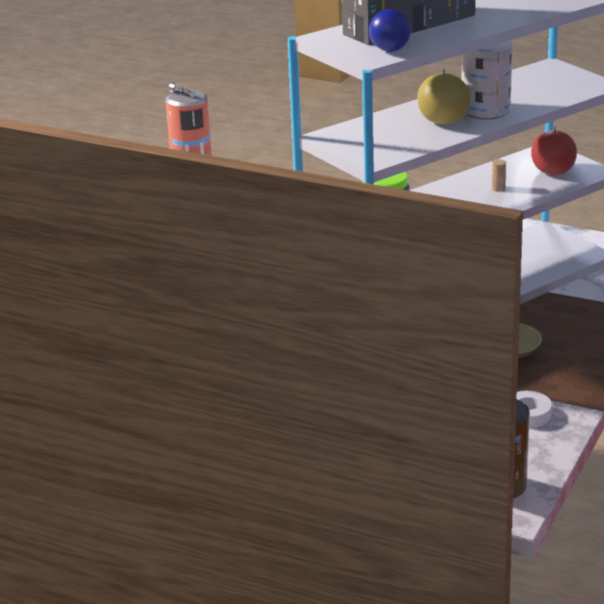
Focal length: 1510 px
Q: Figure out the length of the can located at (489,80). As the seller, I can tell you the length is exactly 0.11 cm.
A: It looks closer to 0.11 m, so I'd double-check that 0.11 cm.
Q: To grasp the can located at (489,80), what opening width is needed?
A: 0.07 m.
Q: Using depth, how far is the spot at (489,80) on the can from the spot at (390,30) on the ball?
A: 0.23 m.
